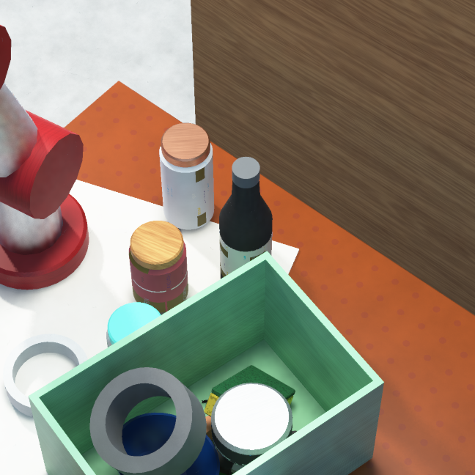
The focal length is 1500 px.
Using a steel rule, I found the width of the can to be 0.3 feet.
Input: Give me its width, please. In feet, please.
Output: 0.3 feet
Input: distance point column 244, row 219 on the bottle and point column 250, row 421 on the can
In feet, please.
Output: 0.8 feet
